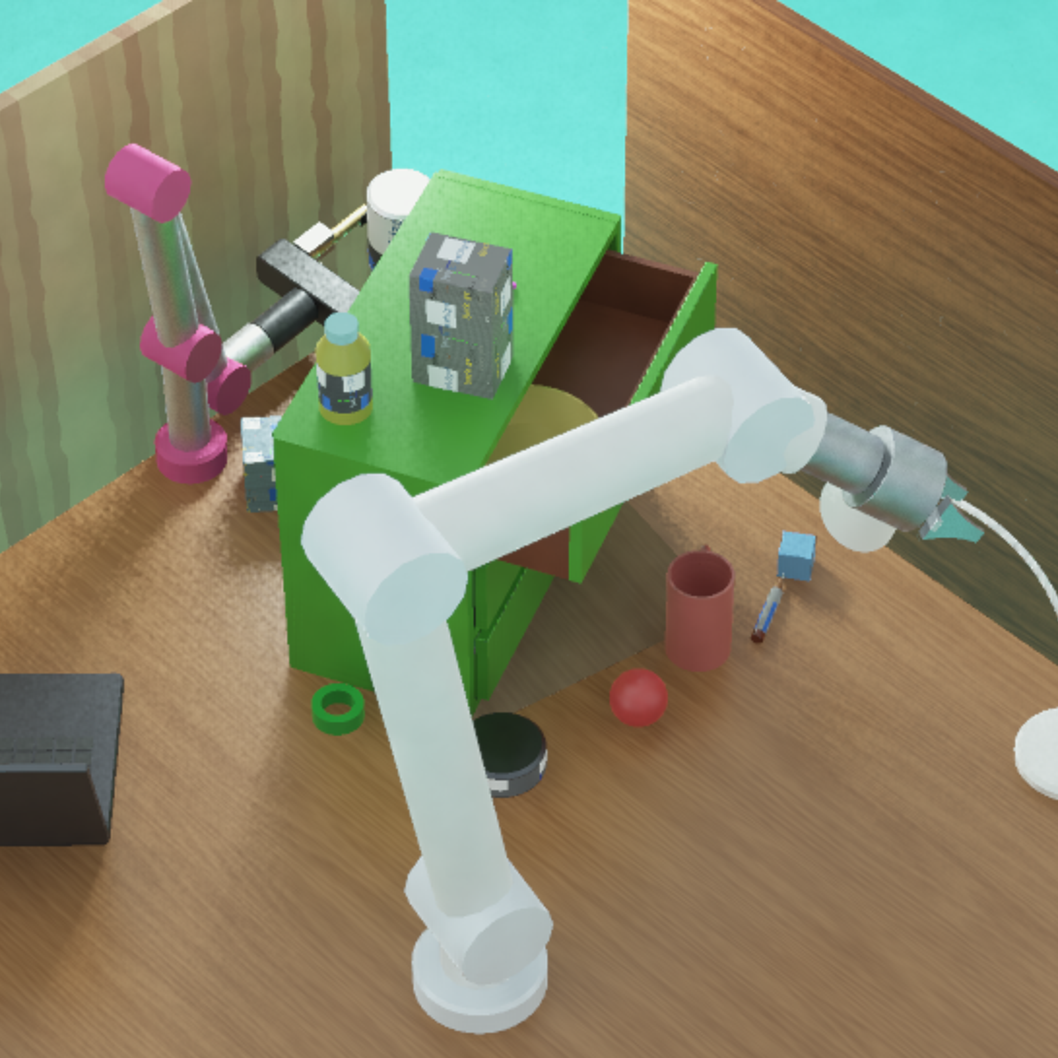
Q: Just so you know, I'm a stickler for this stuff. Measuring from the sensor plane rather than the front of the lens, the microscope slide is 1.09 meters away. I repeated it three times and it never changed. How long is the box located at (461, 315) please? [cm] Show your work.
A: Distance ~ 348.4 cm
Edge pixels: (459, 237), (462, 392)
Apparent size = sqrt((462 - 459)**2 + (392 - 237)**2) = 155 px
Focal length ~ 3770 px
Physical size = distance * apparent size / focal length = 348.4 * 155 / 3770 = 14.3 cm
